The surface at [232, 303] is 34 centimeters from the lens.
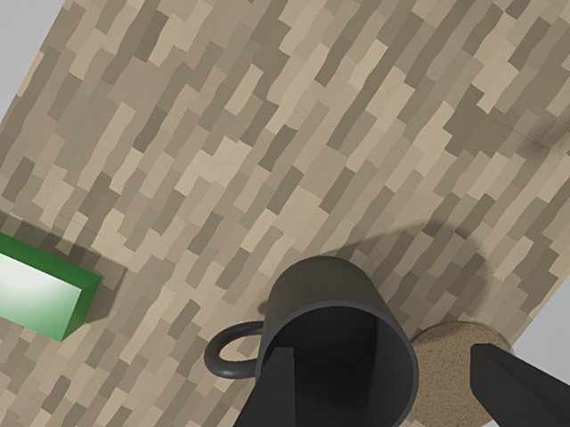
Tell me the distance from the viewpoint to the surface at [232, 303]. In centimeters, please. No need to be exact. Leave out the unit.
34
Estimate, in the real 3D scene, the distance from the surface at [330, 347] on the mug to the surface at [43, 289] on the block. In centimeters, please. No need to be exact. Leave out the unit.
24
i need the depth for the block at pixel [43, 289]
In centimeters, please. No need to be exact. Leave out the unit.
31
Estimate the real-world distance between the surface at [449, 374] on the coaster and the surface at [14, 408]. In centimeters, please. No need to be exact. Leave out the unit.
40
